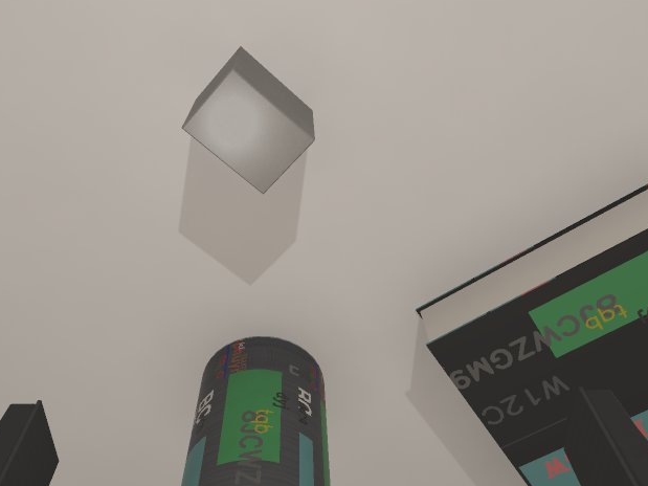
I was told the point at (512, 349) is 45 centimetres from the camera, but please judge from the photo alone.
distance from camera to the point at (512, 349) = 31.1 centimetres
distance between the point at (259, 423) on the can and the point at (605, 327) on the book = 16.5 centimetres
